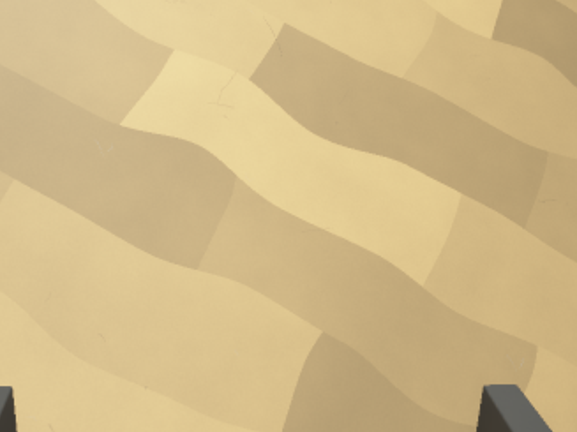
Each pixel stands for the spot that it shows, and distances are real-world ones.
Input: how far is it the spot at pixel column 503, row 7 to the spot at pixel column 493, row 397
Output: 20.5 centimetres.
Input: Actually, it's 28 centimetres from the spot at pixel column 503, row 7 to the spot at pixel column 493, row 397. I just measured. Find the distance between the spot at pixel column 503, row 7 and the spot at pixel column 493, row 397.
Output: 28 centimetres.
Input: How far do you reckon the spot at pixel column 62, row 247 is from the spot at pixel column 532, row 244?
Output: 24.4 centimetres.
